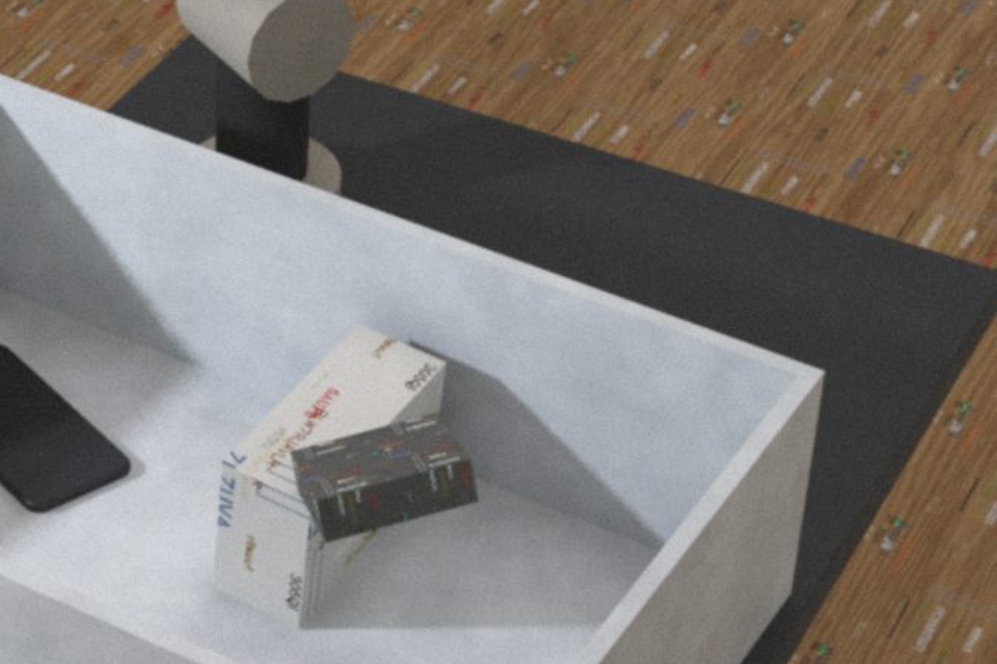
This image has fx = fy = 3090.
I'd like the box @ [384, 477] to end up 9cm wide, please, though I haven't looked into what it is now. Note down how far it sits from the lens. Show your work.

Real span ≈ 9.5 cm
Endpoints: (301, 498), (465, 454)
Span in pixels = √((465 - 301)² + (498 - 454)²) = 170 px
Depth = focal length × real span / span in pixels = 3090 × 9.5 / 170 = 172.7 cm
